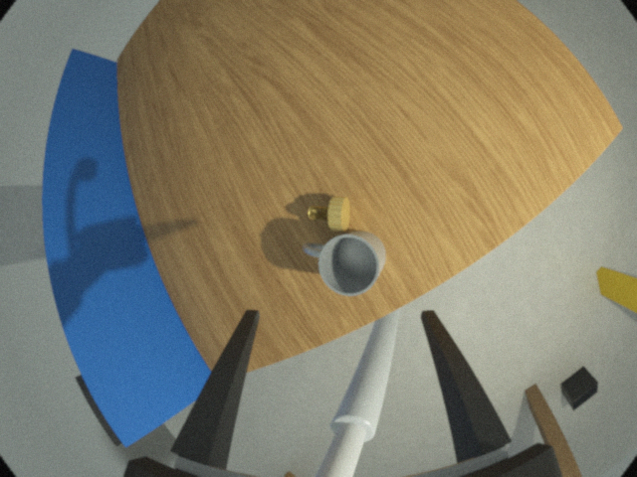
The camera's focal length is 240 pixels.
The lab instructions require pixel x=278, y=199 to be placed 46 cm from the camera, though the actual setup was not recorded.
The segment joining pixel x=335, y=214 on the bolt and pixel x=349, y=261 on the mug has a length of 8 cm.
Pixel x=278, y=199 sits 39 cm from the camera.
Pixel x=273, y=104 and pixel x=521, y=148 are 41 cm apart.
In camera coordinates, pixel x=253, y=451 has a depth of 174 cm.
